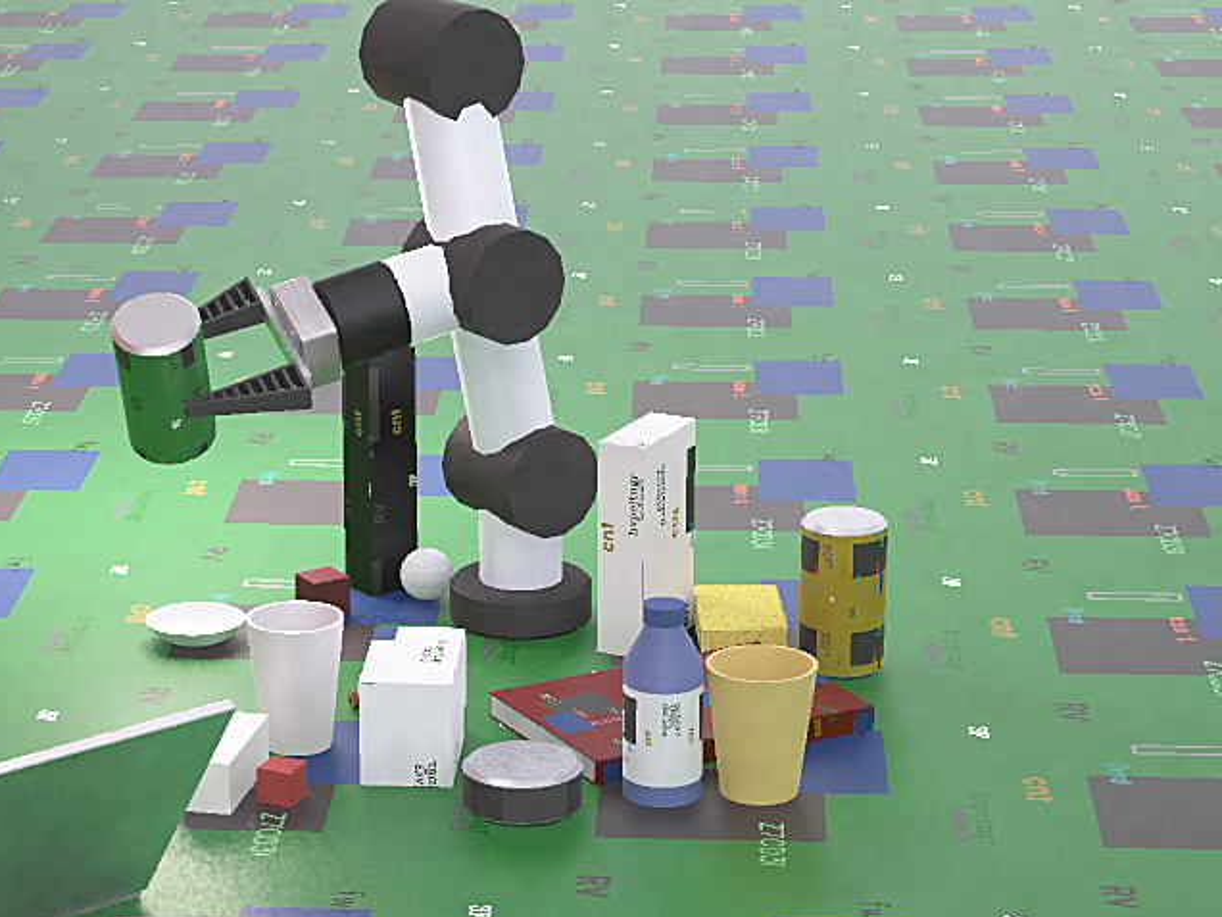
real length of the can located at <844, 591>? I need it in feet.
0.4
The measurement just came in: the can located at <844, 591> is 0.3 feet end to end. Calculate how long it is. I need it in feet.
0.3
